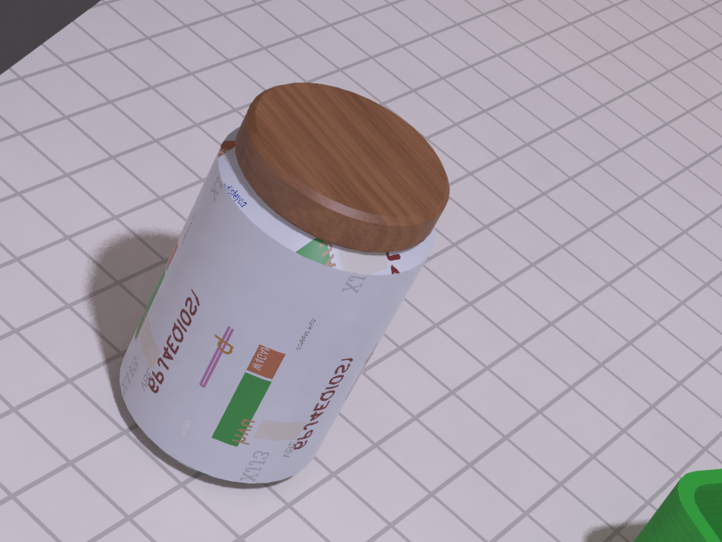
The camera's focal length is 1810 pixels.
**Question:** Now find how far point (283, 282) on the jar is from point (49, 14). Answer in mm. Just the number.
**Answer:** 256

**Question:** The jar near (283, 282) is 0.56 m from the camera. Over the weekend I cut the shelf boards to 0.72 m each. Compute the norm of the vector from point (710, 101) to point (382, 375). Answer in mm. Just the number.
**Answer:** 381

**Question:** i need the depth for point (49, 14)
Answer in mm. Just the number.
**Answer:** 760

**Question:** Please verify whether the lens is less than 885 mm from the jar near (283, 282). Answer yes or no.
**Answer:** yes

